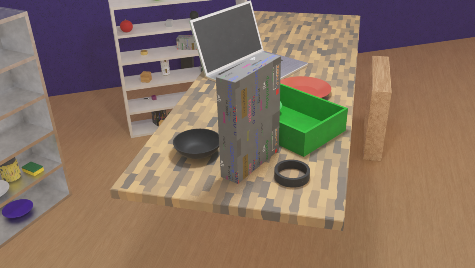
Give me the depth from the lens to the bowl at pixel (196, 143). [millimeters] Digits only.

1368

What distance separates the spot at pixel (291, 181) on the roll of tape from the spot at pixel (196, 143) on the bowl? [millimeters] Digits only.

328

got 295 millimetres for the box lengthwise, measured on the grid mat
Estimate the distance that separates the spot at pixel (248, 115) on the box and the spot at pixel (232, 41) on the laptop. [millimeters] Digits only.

781

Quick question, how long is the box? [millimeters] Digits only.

295

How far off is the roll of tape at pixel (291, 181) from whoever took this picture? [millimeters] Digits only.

1178

